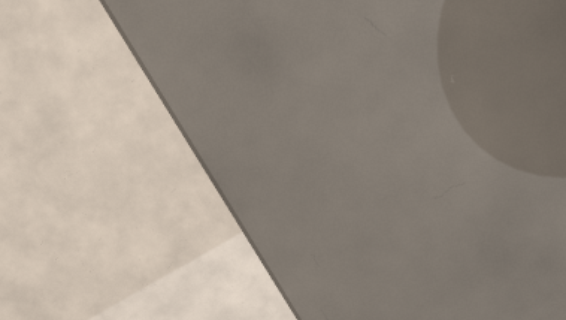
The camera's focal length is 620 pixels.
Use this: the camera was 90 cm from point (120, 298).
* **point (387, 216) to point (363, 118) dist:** 3.8 cm
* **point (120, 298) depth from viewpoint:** 90 cm
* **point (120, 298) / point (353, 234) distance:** 74.1 cm
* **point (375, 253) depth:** 23.6 cm
